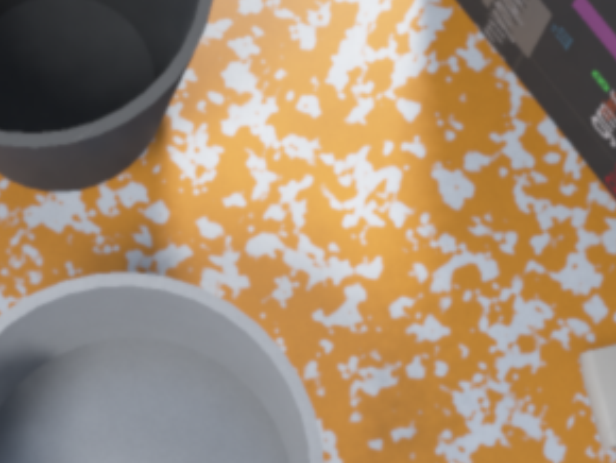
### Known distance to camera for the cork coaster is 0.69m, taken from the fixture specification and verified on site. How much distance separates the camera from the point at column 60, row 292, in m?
0.466m

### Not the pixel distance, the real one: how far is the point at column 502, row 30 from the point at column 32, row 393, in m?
0.155m

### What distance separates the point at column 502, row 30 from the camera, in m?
0.55m

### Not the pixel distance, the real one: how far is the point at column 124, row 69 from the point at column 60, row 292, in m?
0.106m

